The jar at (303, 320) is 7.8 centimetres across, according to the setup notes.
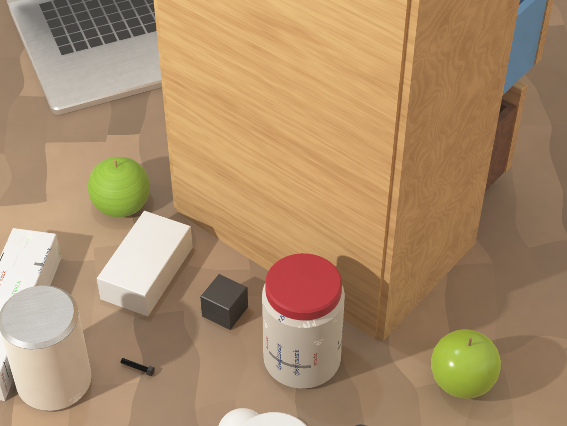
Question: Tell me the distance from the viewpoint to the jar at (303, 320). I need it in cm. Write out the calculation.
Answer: Real size = 7.8 cm, as given
Edge pixels: (262, 320), (342, 320)
Apparent size = 342 - 262 = 80 px
Focal length ~ 1190 px
Distance = focal length * real size / apparent size = 1190 * 7.8 / 80 = 116.0 cm
